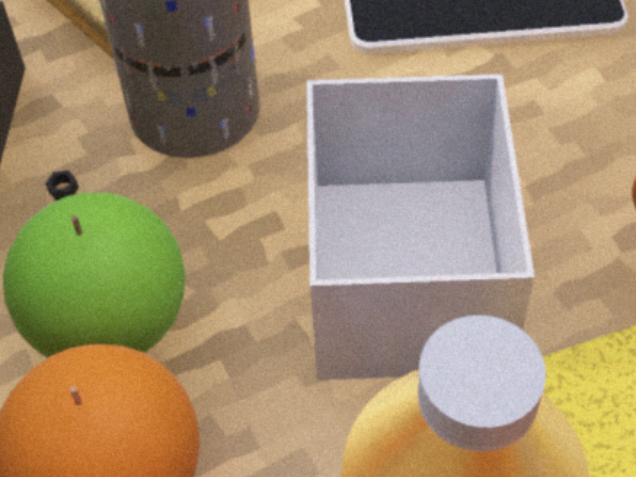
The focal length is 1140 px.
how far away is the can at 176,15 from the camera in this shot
Roughly 0.48 m from the viewpoint.
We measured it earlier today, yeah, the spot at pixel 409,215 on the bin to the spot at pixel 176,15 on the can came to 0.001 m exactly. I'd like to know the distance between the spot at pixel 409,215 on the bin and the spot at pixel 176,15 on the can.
About 0.14 m, going by the photo. Is 0.001 m a typo?
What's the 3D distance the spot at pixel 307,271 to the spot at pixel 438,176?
0.08 m
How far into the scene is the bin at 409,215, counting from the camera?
0.54 m from the camera.
